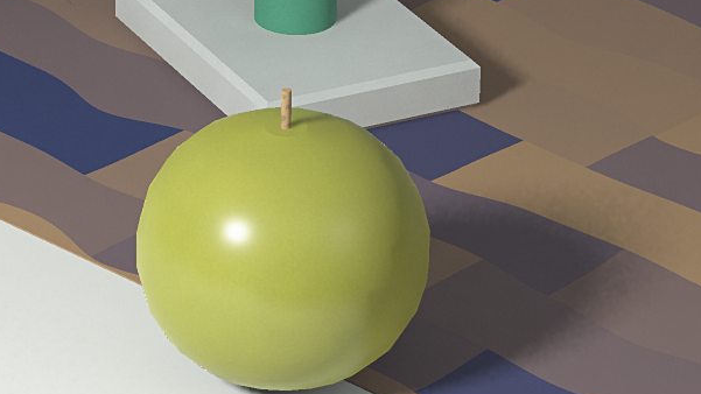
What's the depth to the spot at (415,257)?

1109 mm.

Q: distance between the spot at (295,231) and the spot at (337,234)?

11 mm.

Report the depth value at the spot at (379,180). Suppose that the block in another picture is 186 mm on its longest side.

1104 mm.

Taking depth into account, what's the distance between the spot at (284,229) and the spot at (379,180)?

30 mm.

